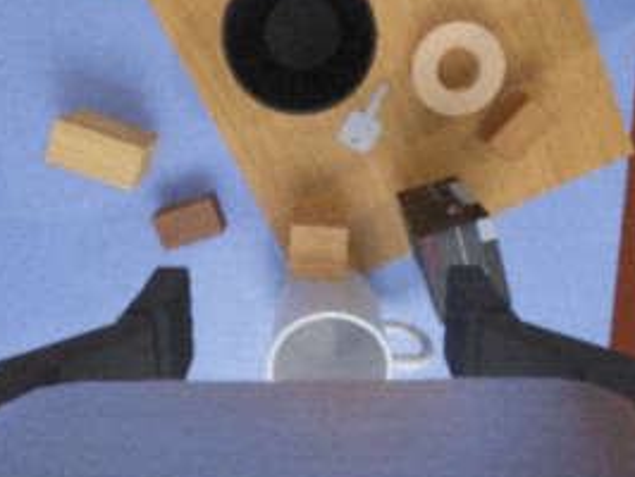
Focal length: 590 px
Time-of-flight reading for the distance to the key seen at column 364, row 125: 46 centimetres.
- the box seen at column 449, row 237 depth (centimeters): 38.8
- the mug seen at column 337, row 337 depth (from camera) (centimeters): 52.9
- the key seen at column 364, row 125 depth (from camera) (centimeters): 46
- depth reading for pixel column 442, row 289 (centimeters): 40.2
